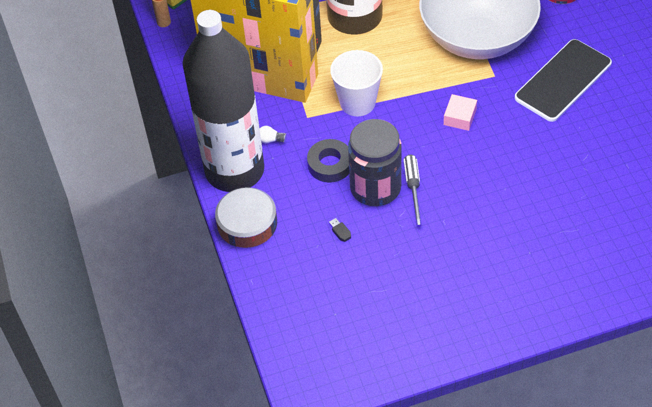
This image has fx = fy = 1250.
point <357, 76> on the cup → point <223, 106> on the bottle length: 30 cm
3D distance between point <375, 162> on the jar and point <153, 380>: 115 cm
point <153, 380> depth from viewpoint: 266 cm
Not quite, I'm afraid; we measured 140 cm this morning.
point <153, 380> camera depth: 140 cm
